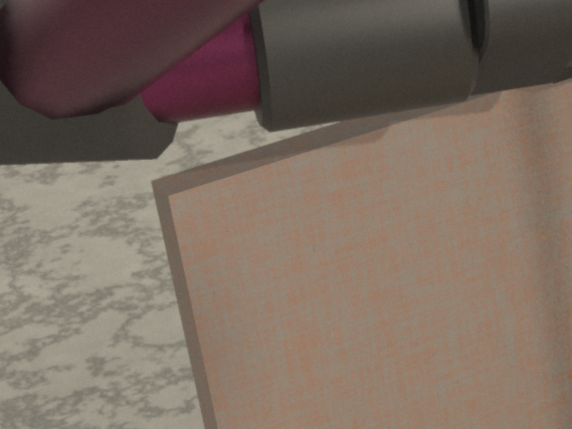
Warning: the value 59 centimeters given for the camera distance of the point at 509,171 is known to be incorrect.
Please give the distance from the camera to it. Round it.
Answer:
Approx. 76 centimeters.
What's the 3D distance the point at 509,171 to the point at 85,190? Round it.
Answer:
Approx. 286 centimeters.
